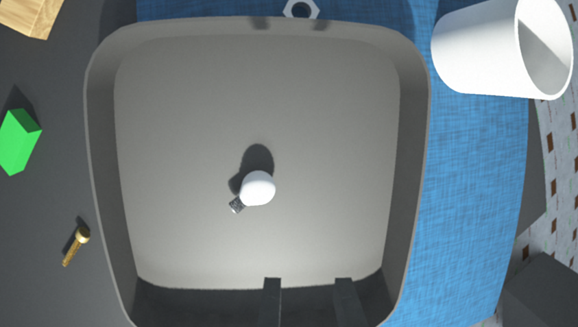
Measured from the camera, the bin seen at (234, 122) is 9.4 in away.
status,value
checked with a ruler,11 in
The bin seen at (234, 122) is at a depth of 11 in.
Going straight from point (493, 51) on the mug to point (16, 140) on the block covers 18.7 in.
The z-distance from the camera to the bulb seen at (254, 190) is 10.4 in.
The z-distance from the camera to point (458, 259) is 14.2 in.
